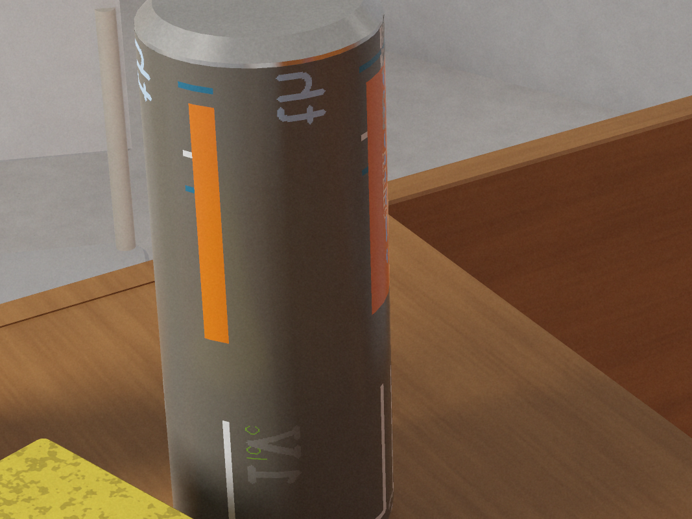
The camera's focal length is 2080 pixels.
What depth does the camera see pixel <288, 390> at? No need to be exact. 18 inches
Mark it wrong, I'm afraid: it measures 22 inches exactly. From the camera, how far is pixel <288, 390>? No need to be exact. 22 inches
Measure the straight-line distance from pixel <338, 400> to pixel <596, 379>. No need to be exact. 6 inches
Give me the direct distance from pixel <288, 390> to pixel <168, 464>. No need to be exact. 4 inches
